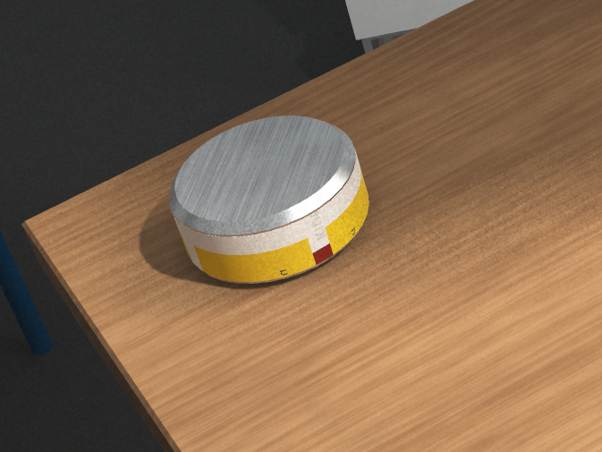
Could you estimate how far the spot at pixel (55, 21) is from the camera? about 2.804 m
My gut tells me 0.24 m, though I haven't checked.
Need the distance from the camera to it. about 2.804 m
